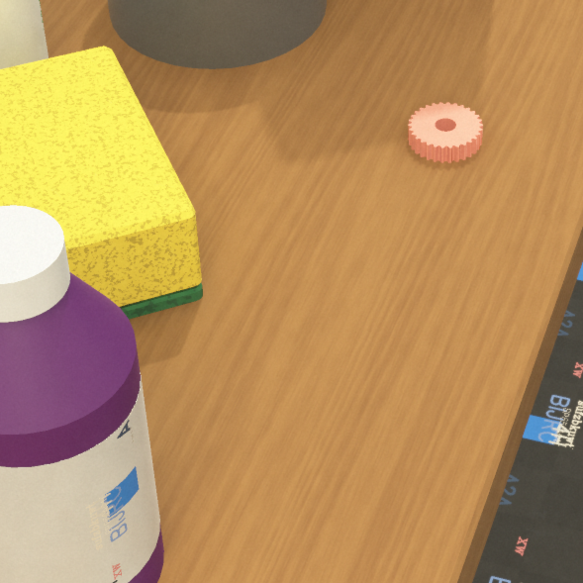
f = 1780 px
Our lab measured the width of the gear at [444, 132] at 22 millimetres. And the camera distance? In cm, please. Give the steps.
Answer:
Real size ≈ 2.2 cm (your figure)
Endpoints: (408, 132), (481, 132)
Apparent size = 481 - 408 = 73 px
Distance from the camera = focal length · real size / apparent size = 1780 · 2.2 / 73 = 53.6 cm
